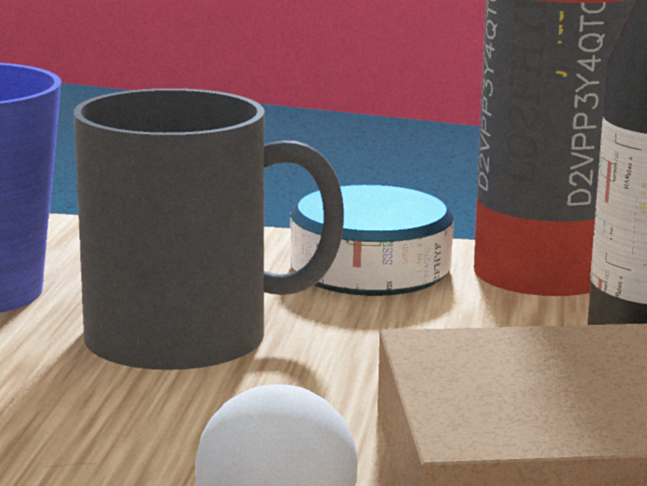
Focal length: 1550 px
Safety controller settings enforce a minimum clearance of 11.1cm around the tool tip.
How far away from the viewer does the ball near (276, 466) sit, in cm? 51.4cm
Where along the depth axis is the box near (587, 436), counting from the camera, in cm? 54.3cm
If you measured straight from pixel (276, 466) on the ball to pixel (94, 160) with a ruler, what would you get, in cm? 21cm
